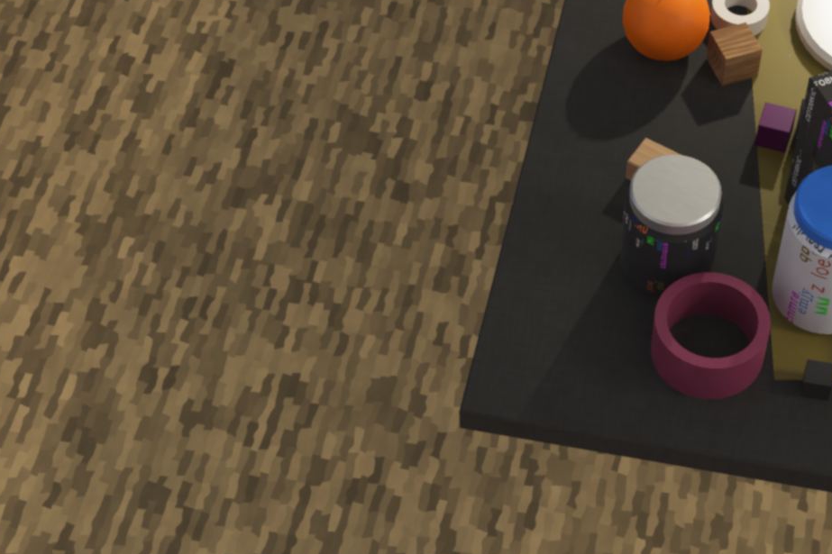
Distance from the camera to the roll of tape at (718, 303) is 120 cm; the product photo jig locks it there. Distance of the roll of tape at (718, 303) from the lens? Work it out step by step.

Depth ~ 120.0 cm (from the question)
No estimate is needed, so the answer is 120.0 cm.
